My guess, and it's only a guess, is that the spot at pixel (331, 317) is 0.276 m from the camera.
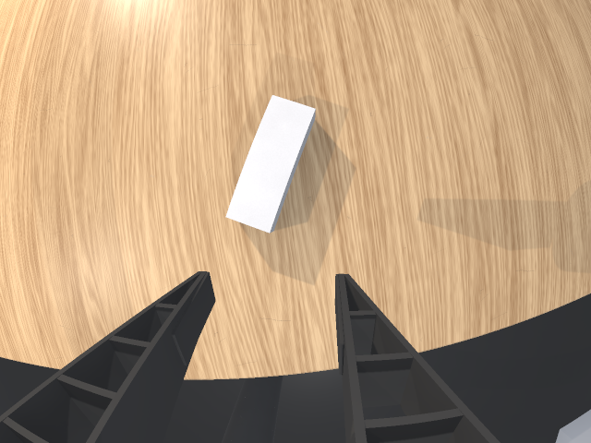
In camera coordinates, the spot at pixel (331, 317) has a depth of 0.209 m.
